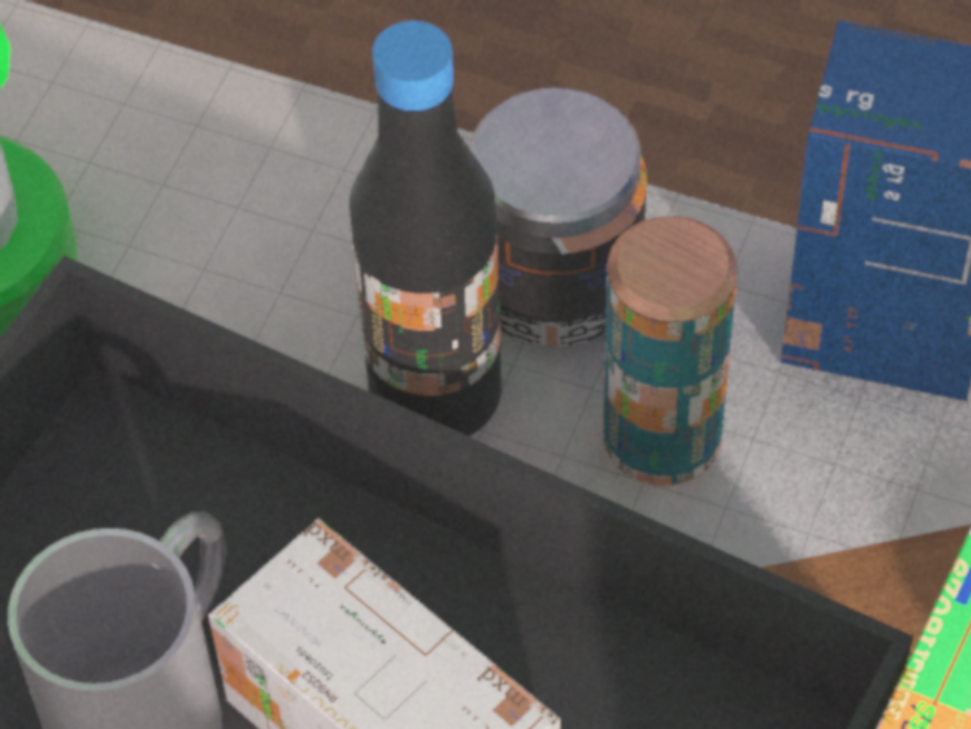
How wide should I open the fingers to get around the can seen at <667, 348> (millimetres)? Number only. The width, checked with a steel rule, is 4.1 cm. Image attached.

41

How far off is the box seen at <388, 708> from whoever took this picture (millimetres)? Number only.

849

